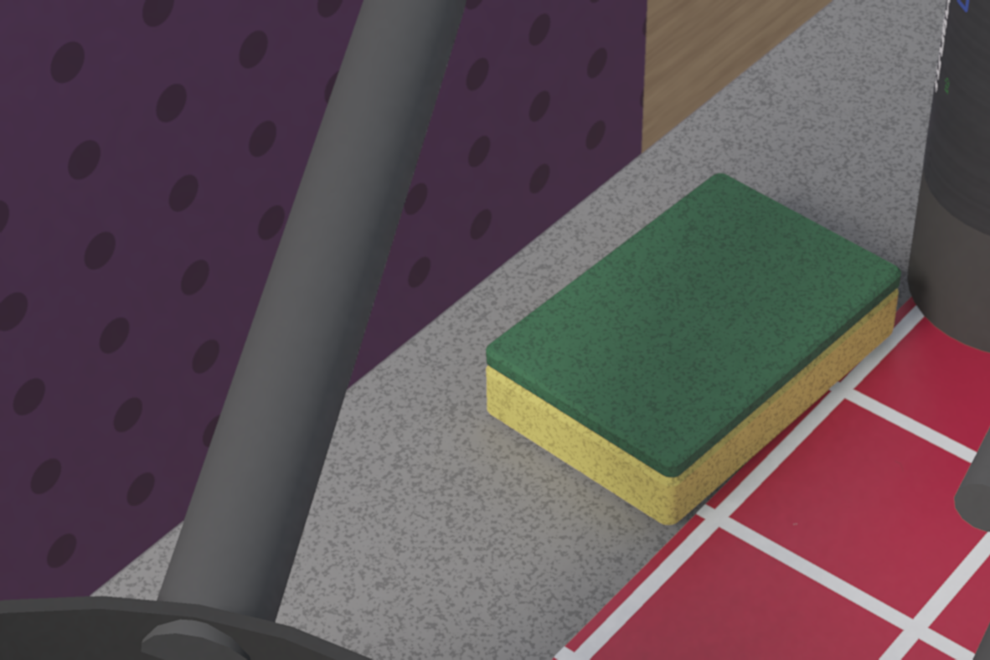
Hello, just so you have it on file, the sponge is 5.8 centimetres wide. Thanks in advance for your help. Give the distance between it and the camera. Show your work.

True span = 5.8 cm (as stated)
Endpoints: (614, 249), (776, 434)
Span in the image = sqrt((776 - 614)^2 + (434 - 249)^2) = 246 px
Focal length ≈ 2310 px
Depth = focal length * true span / span in the image = 2310 * 5.8 / 246 = 54.5 cm
